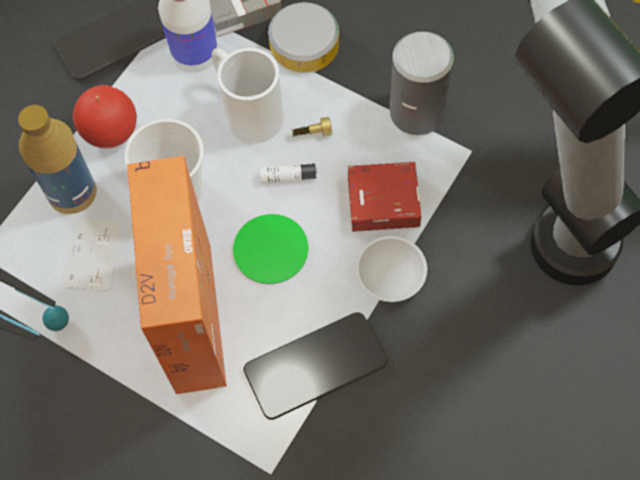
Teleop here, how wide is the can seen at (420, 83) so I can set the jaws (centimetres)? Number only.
6.4

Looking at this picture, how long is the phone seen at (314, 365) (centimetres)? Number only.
14.3

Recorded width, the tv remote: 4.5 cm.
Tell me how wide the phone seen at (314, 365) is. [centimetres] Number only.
7

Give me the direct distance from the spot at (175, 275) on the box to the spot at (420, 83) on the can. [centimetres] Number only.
36.5

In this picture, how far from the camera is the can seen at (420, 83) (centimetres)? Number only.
114.3

